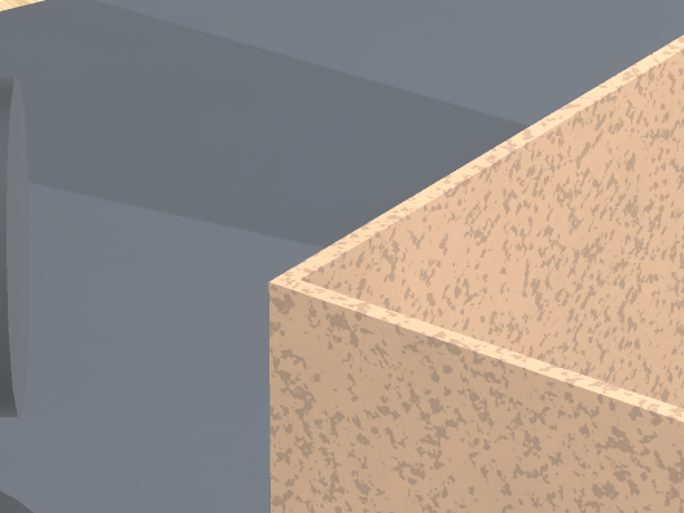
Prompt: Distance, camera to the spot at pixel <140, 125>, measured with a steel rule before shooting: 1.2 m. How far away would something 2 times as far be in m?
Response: 2.4

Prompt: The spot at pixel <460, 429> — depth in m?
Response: 0.754

